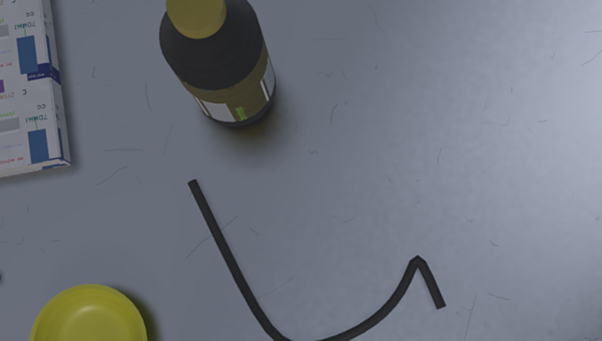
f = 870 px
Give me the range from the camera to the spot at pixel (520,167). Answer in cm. 58.8cm.
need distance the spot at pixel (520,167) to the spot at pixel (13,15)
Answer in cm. 36.4cm.
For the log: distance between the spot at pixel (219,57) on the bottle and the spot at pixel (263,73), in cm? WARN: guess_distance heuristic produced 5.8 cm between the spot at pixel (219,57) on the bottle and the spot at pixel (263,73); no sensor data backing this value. 6.2cm.
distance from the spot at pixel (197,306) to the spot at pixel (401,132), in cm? 18.2cm.
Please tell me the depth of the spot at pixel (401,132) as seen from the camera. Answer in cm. 59.6cm.
